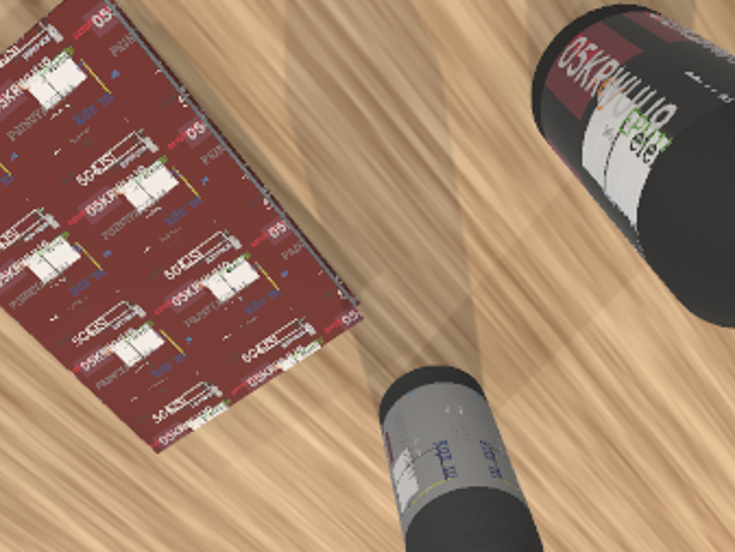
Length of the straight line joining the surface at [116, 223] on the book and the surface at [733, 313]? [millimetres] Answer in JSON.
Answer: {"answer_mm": 230}
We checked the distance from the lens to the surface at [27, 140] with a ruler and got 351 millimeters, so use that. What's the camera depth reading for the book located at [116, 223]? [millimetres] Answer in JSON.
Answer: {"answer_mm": 370}
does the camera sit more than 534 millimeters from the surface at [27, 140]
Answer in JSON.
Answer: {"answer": false}
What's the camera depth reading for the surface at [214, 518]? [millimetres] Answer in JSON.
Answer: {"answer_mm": 462}
